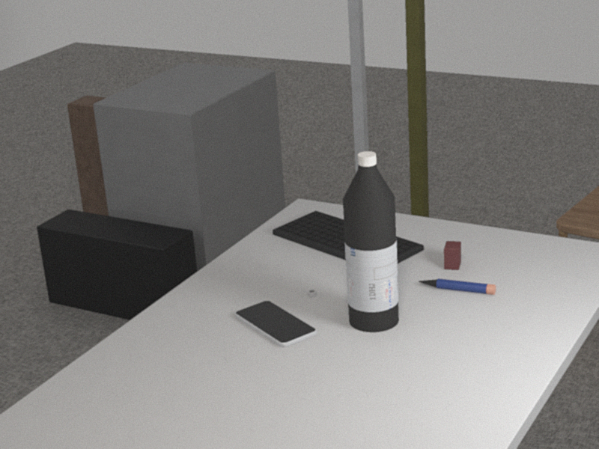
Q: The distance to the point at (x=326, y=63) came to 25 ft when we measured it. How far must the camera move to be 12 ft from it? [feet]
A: That comes to 13 ft.
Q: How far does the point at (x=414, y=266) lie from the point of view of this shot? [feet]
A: The camera is 7.6 ft from the point at (x=414, y=266).
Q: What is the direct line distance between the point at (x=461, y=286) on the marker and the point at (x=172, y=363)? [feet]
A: Straight line: 1.9 ft.
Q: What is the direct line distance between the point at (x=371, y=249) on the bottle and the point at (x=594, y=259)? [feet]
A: Straight line: 1.8 ft.
